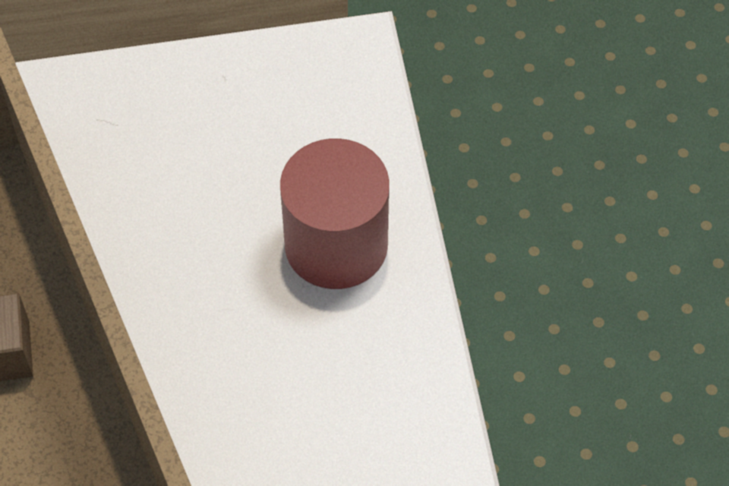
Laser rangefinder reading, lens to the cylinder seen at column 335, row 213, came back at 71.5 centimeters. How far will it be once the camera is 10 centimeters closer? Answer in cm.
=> That would be 61.5 centimeters.
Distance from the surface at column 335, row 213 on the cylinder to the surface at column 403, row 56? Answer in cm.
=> It comes to 115.8 centimeters.
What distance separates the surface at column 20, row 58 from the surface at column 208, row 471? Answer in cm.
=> Straight line: 52.2 centimeters.
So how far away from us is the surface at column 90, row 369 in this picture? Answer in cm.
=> 73.1 centimeters from the camera.
